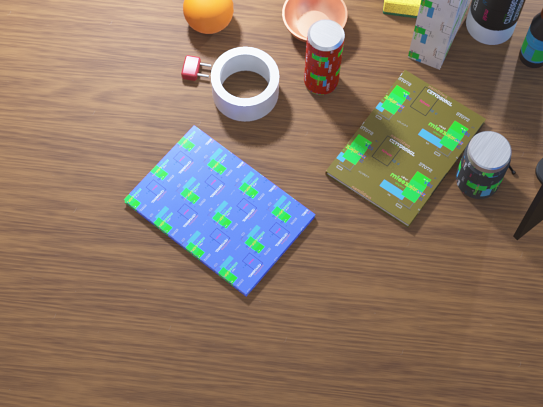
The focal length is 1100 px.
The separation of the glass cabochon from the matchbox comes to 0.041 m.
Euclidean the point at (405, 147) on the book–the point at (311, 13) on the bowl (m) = 0.28
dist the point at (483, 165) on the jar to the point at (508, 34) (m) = 0.29
